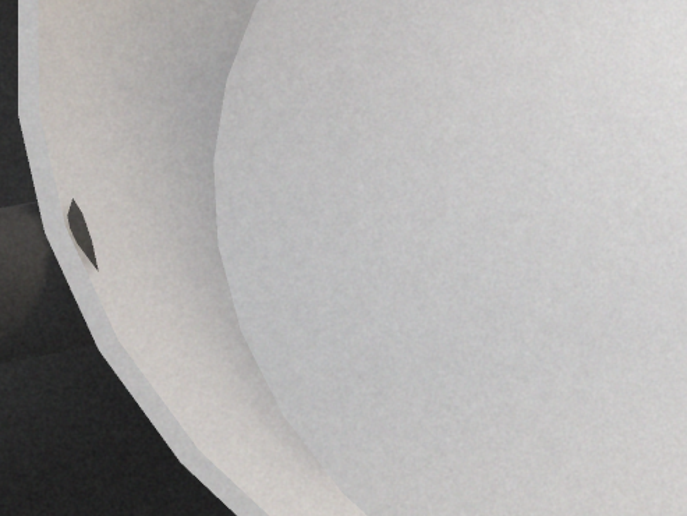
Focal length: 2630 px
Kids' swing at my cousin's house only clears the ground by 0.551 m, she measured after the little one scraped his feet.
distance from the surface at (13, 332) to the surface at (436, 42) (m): 0.104
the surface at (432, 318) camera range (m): 0.407
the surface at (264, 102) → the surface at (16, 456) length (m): 0.073
